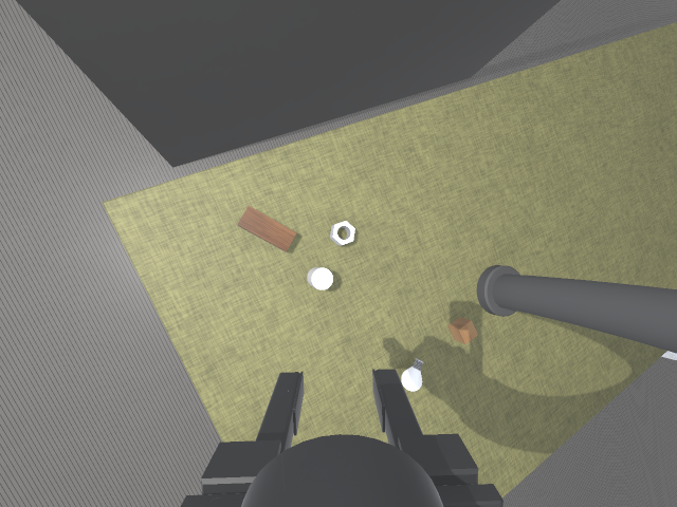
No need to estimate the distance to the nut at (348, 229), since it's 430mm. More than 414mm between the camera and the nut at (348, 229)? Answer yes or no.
Yes
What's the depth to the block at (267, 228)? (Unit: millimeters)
389mm
